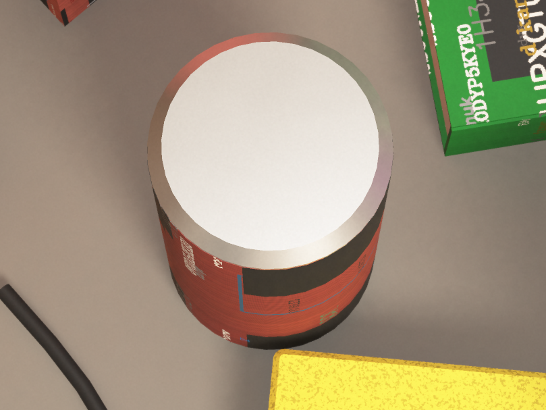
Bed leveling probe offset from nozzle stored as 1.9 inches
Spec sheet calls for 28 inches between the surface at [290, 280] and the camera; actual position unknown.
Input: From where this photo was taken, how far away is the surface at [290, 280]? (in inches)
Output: 23
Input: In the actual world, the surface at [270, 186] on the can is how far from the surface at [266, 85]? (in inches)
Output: 1
